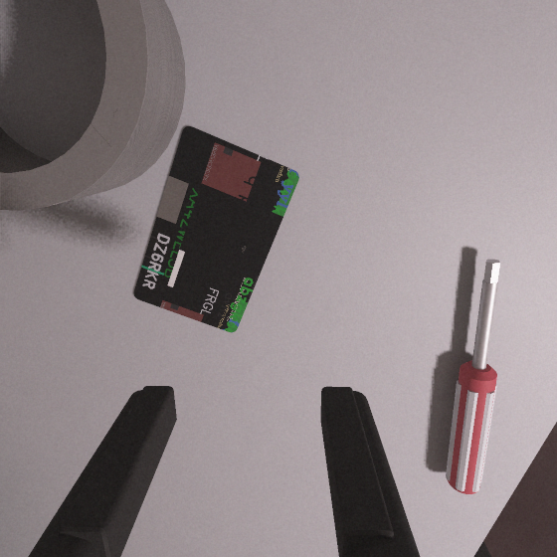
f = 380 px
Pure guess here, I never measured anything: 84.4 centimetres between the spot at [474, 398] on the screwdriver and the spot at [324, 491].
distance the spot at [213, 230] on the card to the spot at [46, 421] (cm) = 14.8
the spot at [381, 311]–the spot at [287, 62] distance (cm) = 12.1
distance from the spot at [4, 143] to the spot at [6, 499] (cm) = 21.3
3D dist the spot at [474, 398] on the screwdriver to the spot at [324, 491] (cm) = 10.8
